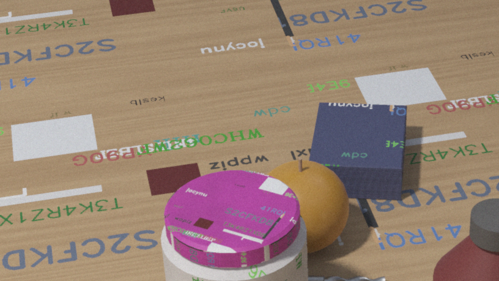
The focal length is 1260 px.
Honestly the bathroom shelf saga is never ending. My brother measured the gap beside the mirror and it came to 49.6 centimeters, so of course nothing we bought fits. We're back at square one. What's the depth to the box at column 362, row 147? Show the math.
Real size ≈ 6.8 cm
Edge pixels: (310, 148), (404, 152)
Apparent size = √((404 - 310)² + (152 - 148)²) = 94 px
Depth = focal length · real size / apparent size = 1260 · 6.8 / 94 = 91.1 cm
